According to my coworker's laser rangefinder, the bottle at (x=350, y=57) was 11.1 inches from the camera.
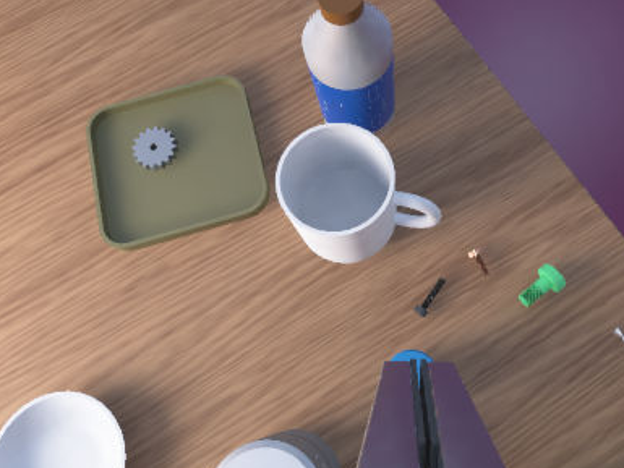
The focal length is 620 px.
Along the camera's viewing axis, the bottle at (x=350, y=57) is 11.1 inches out.
